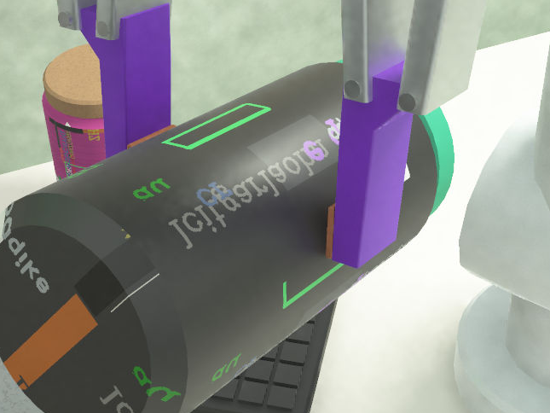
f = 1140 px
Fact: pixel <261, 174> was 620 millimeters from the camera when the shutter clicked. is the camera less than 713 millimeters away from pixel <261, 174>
Yes

